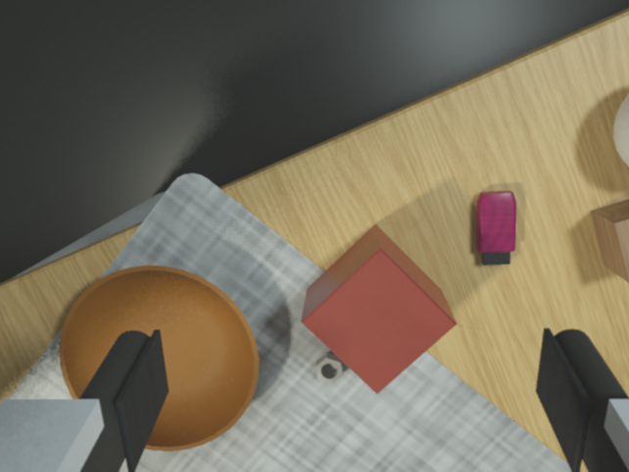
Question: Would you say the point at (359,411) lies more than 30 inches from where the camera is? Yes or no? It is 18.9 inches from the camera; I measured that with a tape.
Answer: no

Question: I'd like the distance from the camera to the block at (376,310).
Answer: 15.2 inches.

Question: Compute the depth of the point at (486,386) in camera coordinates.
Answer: It's 18.5 inches away.

